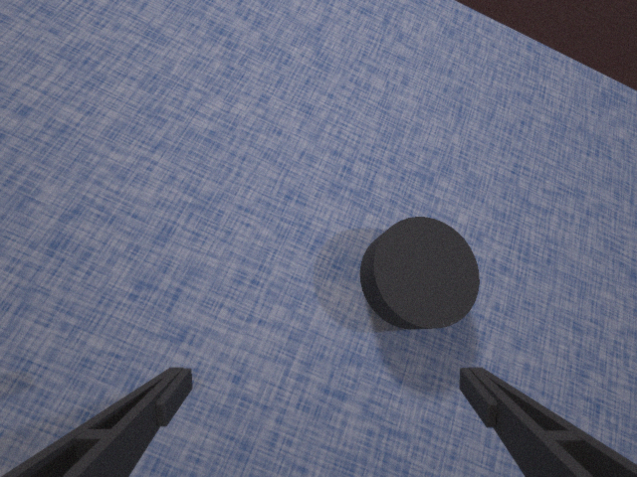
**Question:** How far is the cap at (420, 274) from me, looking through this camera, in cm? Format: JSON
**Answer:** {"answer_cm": 15.5}

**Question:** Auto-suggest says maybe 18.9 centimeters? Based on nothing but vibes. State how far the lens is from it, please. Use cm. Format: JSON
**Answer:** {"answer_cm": 15.5}

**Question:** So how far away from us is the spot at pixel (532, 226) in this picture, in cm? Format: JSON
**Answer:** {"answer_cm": 20.2}

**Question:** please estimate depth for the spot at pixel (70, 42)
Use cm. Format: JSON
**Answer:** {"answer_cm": 18}

